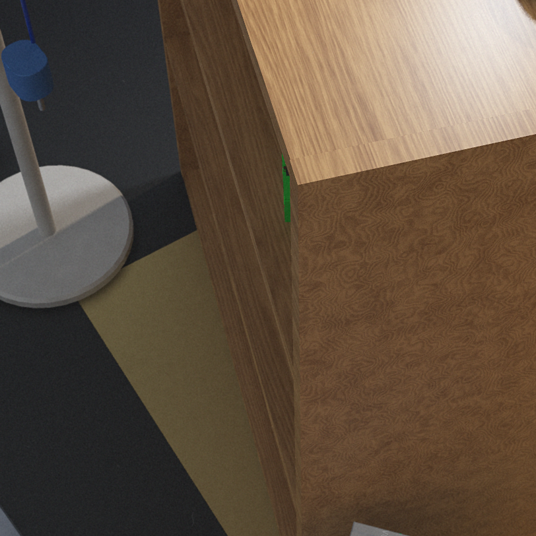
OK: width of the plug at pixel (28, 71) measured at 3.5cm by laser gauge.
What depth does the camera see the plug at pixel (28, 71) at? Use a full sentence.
The plug at pixel (28, 71) is at a depth of 96.9cm.
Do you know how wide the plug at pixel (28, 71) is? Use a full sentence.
Width-wise, the plug at pixel (28, 71) comes in at 3.5cm.
